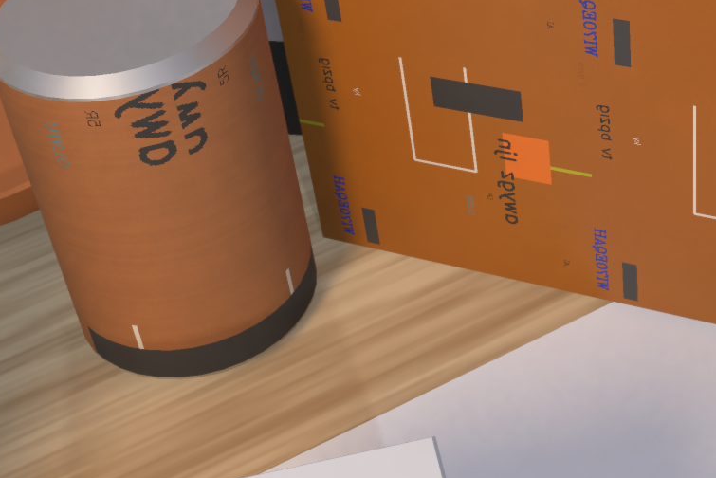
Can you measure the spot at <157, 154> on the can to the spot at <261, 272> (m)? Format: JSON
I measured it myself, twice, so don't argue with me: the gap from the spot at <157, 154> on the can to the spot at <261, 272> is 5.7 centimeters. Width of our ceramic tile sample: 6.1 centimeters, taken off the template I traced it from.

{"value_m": 0.057}

